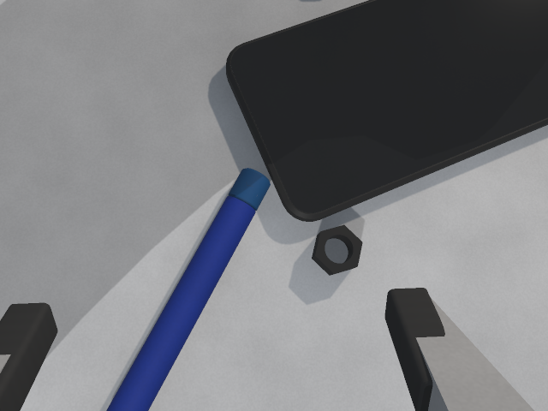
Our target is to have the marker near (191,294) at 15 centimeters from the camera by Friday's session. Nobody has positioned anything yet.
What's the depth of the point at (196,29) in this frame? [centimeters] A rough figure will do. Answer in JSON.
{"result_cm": 21}
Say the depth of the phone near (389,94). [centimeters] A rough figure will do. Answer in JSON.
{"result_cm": 20}
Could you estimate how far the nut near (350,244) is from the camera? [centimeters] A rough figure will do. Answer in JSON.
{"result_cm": 18}
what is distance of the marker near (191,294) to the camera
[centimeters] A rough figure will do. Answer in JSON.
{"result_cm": 17}
